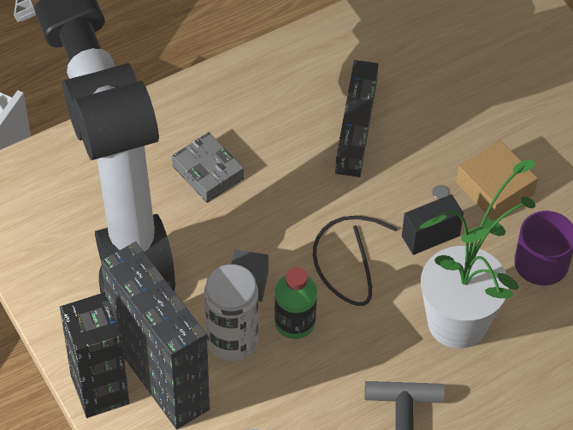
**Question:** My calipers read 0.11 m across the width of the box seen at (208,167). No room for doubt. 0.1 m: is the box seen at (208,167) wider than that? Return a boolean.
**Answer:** True

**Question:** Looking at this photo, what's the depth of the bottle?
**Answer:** About 3.32 m

